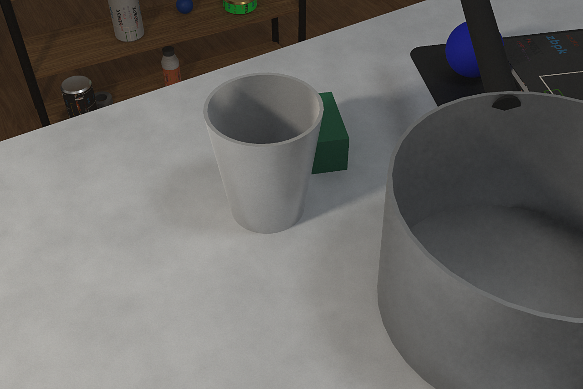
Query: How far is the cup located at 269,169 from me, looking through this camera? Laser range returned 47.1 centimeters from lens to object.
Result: That's 47.1 centimeters.
